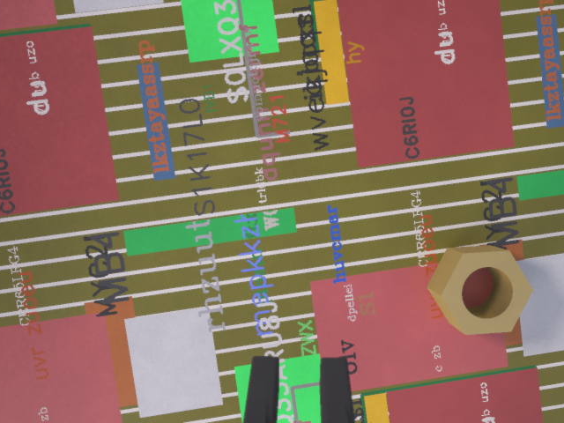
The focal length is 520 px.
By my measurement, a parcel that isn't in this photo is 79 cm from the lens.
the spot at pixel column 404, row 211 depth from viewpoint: 26 cm
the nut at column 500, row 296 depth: 25 cm
